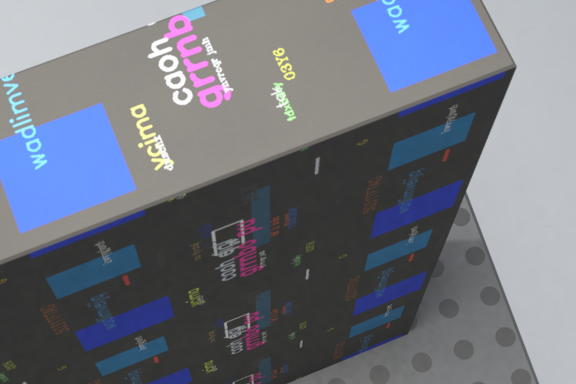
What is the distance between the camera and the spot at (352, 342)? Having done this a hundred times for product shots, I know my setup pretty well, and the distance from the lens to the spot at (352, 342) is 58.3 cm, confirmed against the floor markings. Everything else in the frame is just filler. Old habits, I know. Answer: 58.3 cm
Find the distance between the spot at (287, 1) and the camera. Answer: 34.9 cm
